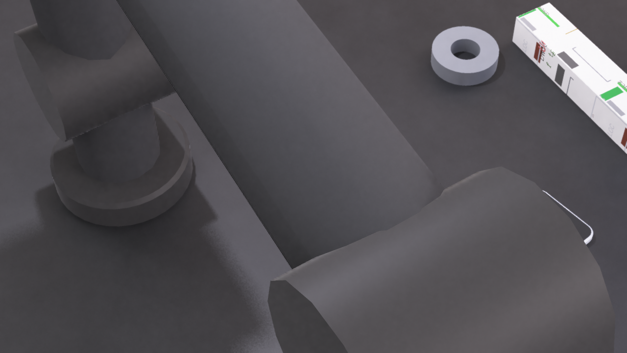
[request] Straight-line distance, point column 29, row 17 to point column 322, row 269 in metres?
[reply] 0.888
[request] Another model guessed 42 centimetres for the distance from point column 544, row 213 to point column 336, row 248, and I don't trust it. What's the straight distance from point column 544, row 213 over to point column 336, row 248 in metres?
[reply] 0.09
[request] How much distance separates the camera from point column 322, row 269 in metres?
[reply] 0.453
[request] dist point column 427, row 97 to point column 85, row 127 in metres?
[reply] 0.381
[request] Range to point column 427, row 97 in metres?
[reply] 1.156
